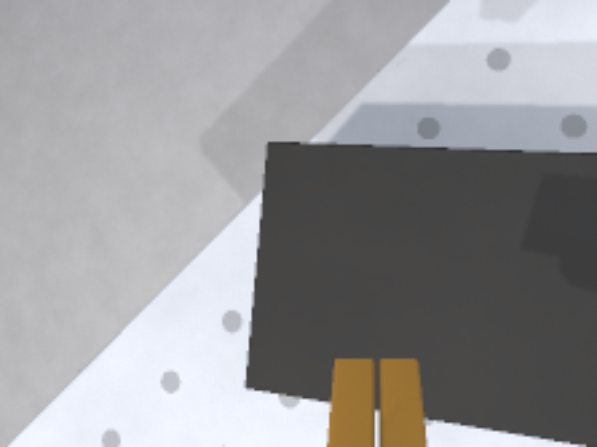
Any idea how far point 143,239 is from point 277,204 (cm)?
About 86.8 cm apart.
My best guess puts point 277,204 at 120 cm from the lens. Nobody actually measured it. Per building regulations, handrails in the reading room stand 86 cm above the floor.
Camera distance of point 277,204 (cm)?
It's 20.9 cm away.
